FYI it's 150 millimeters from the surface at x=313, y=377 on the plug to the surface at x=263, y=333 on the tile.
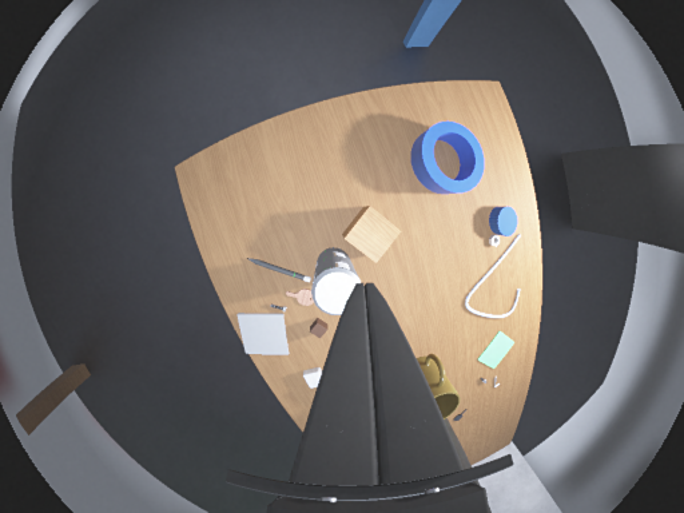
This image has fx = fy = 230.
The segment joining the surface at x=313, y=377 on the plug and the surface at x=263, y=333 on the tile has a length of 150 millimeters.
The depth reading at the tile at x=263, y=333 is 457 millimeters.
